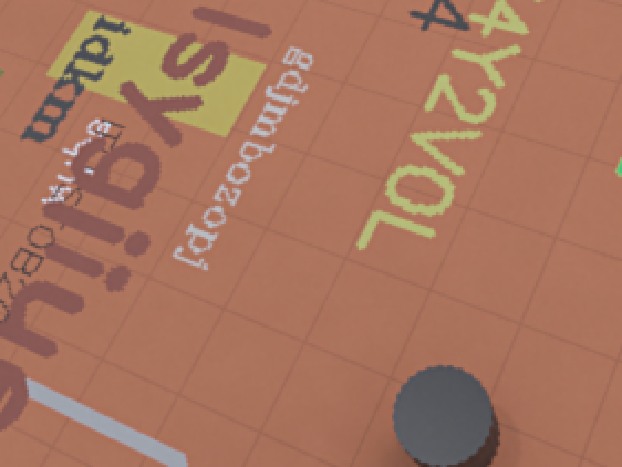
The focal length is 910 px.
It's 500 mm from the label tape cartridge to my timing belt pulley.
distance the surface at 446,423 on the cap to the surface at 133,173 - 112 mm
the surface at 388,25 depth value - 242 mm
